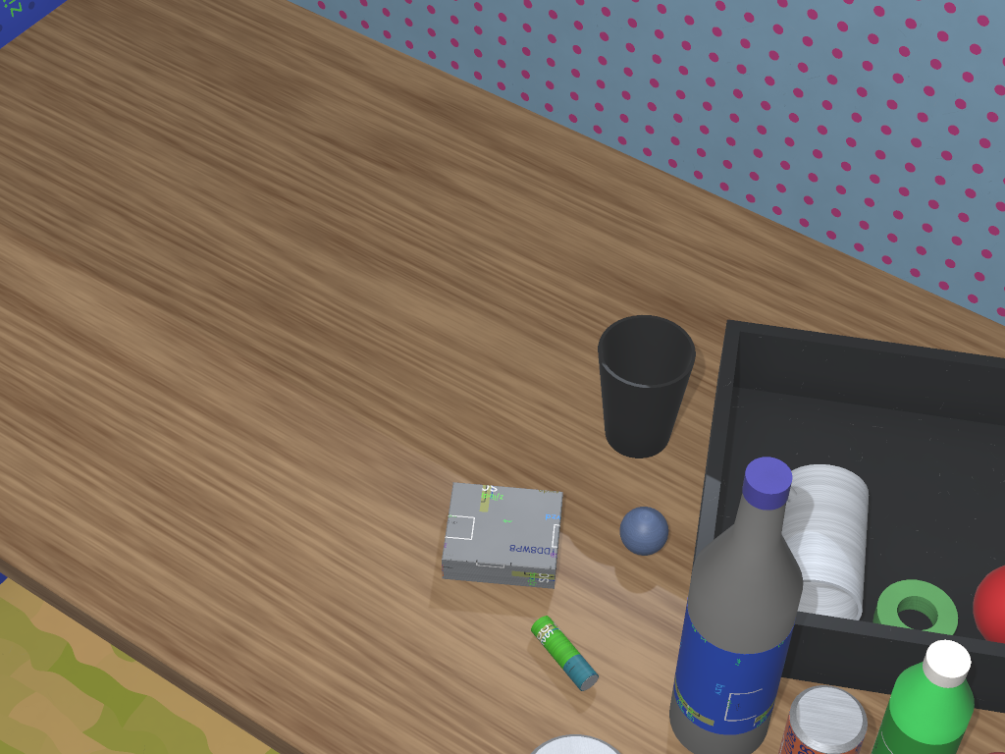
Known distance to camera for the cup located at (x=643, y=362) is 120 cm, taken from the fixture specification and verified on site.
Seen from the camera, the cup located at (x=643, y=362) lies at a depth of 120 cm.
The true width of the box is 7 cm.
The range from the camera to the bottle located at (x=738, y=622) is 94 cm.
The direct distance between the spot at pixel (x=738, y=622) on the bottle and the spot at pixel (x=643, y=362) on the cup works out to 29 cm.
